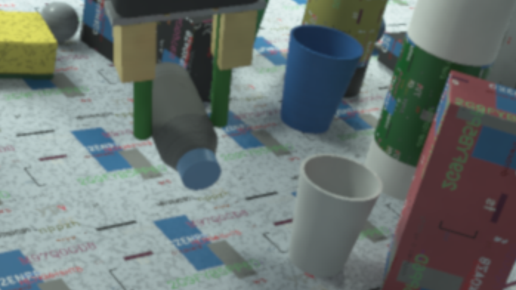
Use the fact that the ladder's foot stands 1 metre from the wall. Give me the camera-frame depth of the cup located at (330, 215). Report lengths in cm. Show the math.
Actual size ≈ 10.1 cm
Edges: (297, 265), (350, 159)
Size in the image = √((350 − 297)² + (265 − 159)²) = 119 px
Focal length ≈ 1010 px
Distance = focal length × actual size / size in the image = 1010 × 10.1 / 119 = 85.7 cm
